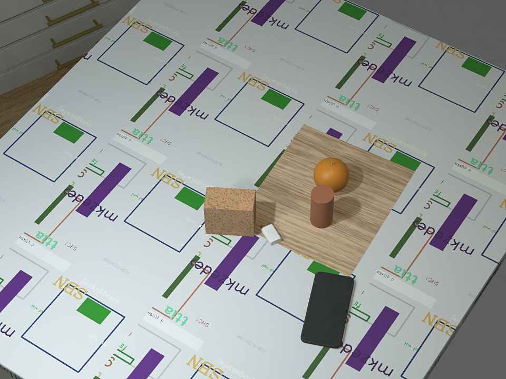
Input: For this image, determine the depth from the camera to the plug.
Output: That's 2.38 m.
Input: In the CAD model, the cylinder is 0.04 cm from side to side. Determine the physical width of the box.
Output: The box: about 0.1 m.
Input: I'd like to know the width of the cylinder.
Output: That 0.04 cm doesn't fit this picture. I'd estimate 0.04 m.
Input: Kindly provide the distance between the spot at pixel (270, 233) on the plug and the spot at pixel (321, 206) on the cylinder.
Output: It's about 0.12 m.
